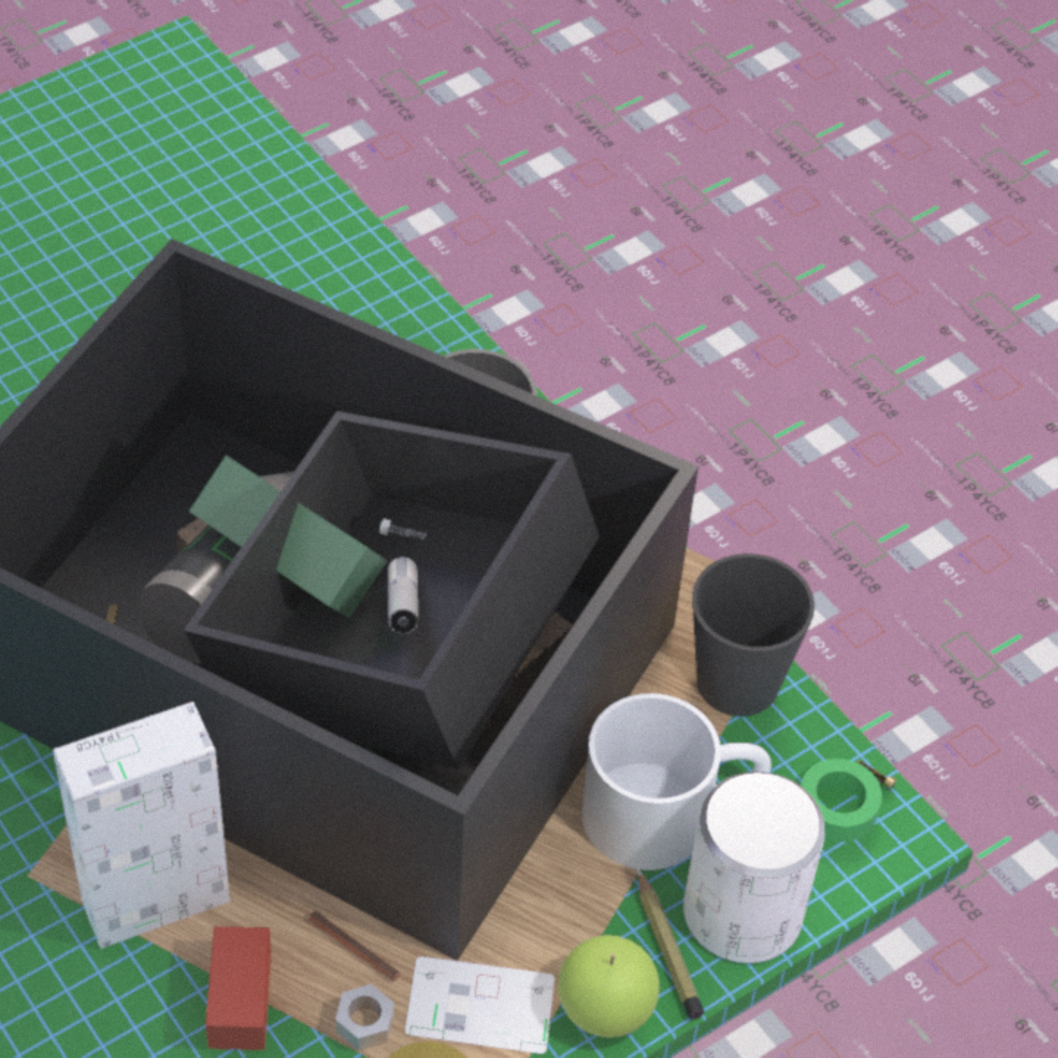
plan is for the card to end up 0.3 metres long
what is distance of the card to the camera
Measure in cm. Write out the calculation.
Real size ~ 8.5 cm
Endpoints: (411, 995), (549, 1014)
Size in pixels = sqrt((549 - 411)**2 + (1014 - 995)**2) = 139 px
Focal length ~ 2470 px
Depth = focal length * real size / size in pixels = 2470 * 8.5 / 139 = 151.0 cm
